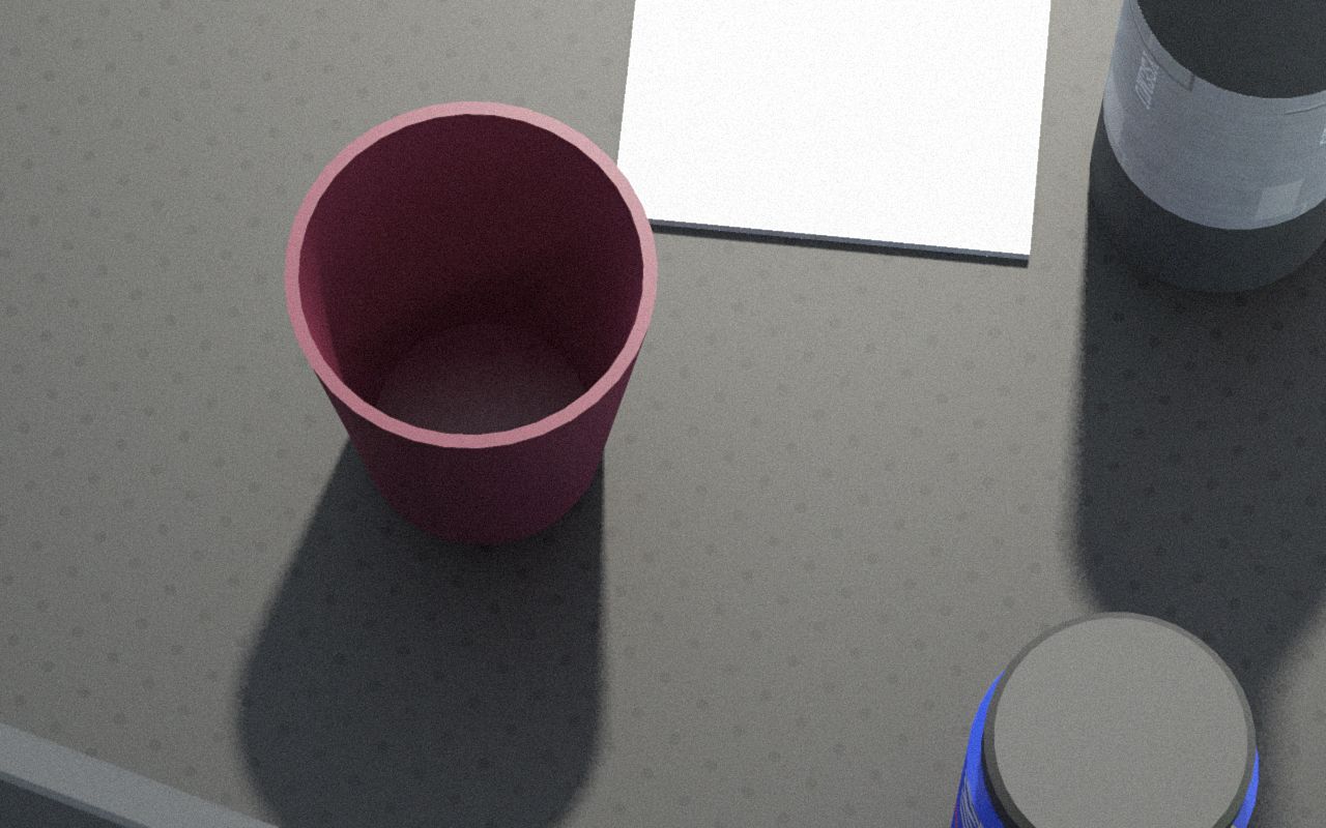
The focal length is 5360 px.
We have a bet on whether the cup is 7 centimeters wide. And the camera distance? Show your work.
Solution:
Real size ~ 7.9 cm
Endpoints: (330, 398), (649, 224)
Size in the image = sqrt((649 - 330)**2 + (398 - 224)**2) = 363 px
Distance = focal length * real size / size in the image = 5360 * 7.9 / 363 = 116.7 cm
